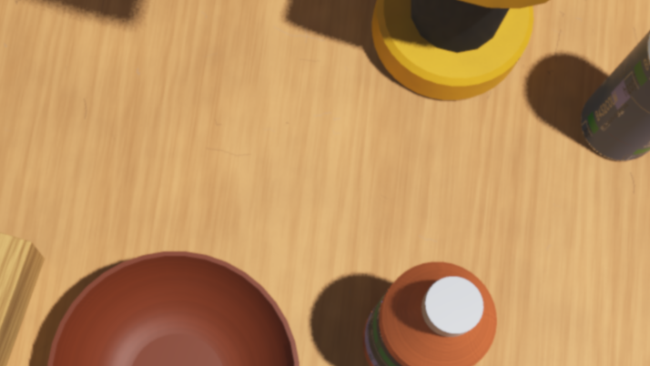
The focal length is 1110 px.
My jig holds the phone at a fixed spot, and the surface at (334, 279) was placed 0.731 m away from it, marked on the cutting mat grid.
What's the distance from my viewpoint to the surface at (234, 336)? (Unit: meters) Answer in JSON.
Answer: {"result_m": 0.707}
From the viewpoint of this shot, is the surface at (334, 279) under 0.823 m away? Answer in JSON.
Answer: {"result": true}
